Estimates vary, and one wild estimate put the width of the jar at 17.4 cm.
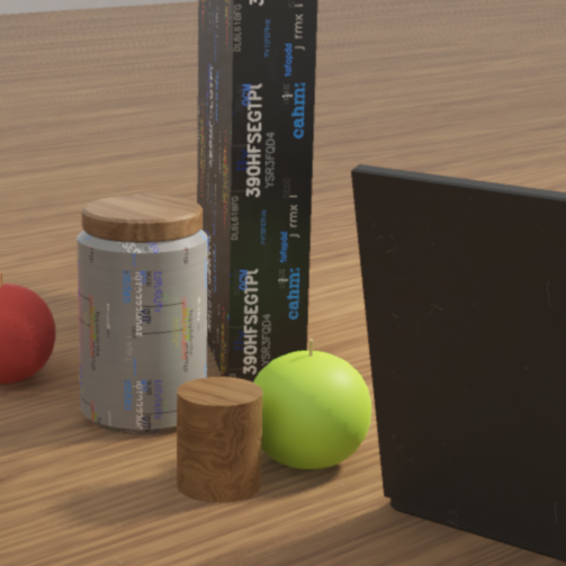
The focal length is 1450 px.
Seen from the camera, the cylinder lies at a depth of 82.6 cm.
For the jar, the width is 8.2 cm.
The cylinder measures 4.9 cm across.
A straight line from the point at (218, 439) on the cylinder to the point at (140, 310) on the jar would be 12.1 cm long.
